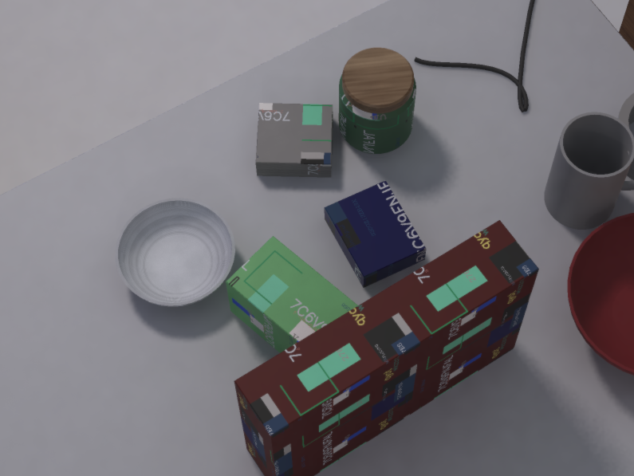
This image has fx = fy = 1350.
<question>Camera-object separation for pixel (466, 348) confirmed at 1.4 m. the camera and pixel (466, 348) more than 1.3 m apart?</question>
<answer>Yes</answer>
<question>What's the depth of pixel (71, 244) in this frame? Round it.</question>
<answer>Roughly 1.6 m</answer>
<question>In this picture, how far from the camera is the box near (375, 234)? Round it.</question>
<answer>Roughly 1.5 m</answer>
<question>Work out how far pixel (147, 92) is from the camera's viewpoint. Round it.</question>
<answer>Roughly 2.8 m</answer>
